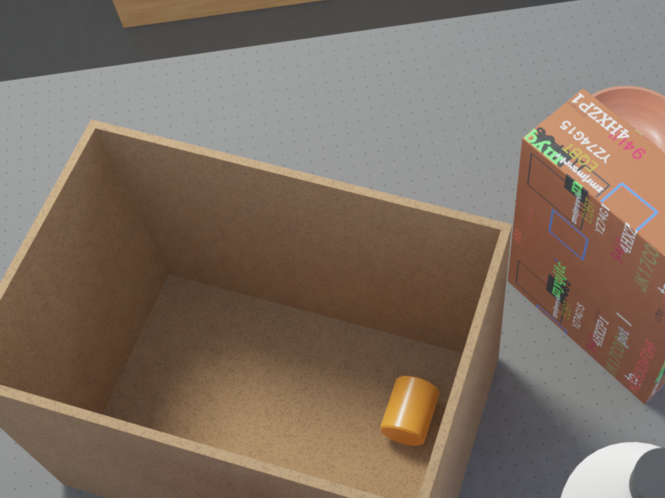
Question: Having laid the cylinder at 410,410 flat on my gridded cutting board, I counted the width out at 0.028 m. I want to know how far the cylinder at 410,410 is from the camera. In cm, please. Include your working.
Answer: Actual size ~ 2.8 cm, as given
Edges: (388, 403), (431, 417)
Size in pixels = sqrt((431 - 388)**2 + (417 - 403)**2) = 45 px
Focal length ~ 1060 px
Depth = focal length * actual size / size in pixels = 1060 * 2.8 / 45 = 66.0 cm
